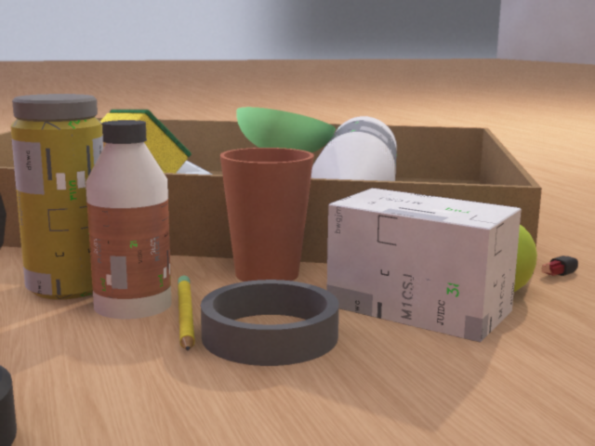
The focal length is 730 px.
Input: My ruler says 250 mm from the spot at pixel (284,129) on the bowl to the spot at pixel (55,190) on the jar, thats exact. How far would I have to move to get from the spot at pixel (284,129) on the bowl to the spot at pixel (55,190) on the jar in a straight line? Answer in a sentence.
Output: The direct distance between the spot at pixel (284,129) on the bowl and the spot at pixel (55,190) on the jar works out to 250 mm.
